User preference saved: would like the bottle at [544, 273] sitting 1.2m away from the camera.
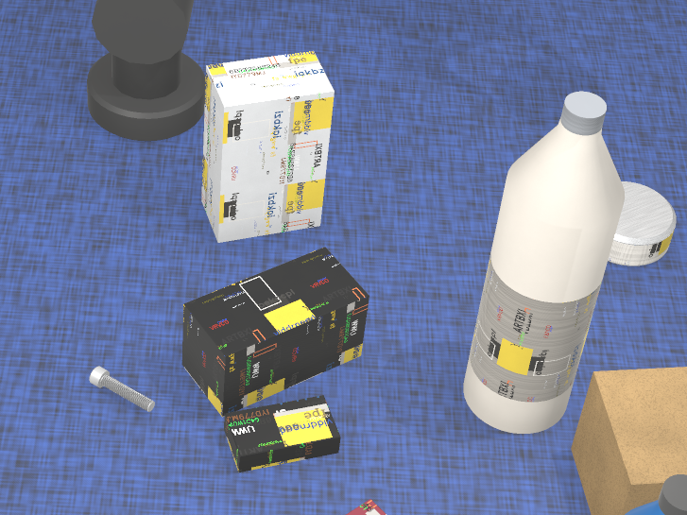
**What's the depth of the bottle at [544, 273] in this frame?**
1.21m.

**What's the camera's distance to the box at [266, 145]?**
1.41m.

